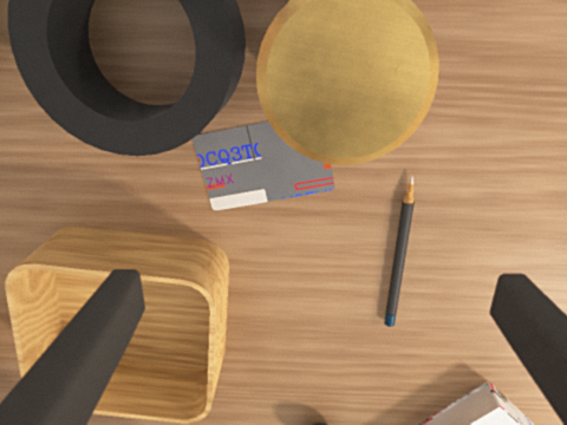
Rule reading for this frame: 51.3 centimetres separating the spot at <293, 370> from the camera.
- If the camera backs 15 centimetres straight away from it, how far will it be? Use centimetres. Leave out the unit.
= 66.3
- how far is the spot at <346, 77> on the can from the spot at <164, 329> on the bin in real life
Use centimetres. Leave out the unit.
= 36.9
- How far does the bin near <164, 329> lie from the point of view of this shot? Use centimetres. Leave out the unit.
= 49.4
